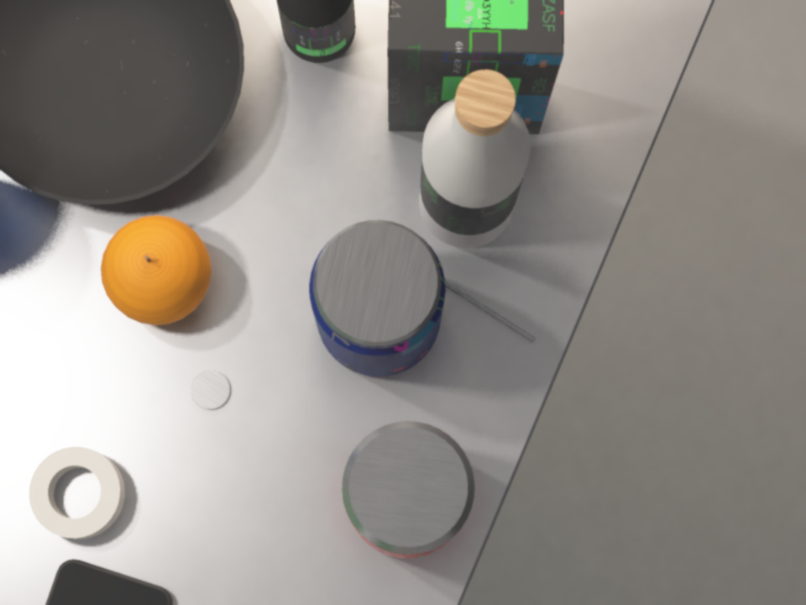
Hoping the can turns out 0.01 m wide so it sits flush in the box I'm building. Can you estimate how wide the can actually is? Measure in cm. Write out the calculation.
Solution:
Distance from the camera ≈ 95.4 cm
Opposite edges: (360, 441), (454, 536)
Span in the image = sqrt((454 - 360)^2 + (536 - 441)^2) = 134 px
Focal length ≈ 1720 px
Real span = distance from the camera * span in the image / focal length = 95.4 * 134 / 1720 = 7.4 cm
